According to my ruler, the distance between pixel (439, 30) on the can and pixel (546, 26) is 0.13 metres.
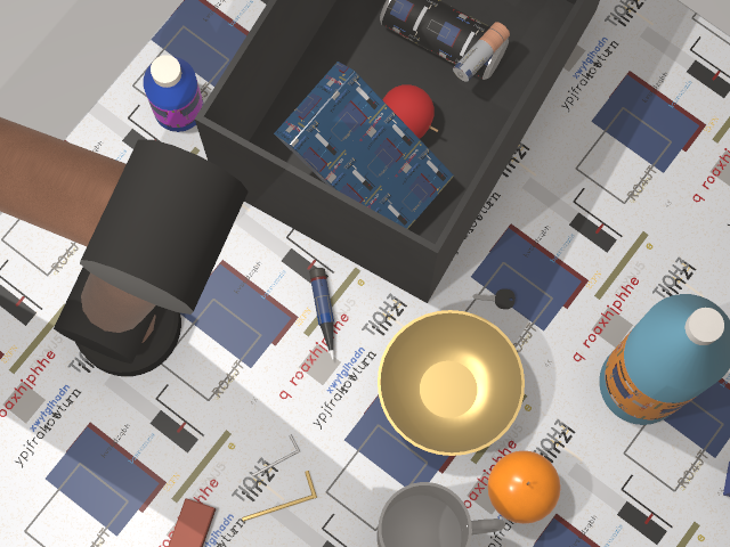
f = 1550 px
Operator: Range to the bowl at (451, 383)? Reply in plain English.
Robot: That's 1.573 metres.
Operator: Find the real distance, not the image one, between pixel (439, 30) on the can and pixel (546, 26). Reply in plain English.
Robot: Straight line: 0.13 metres.
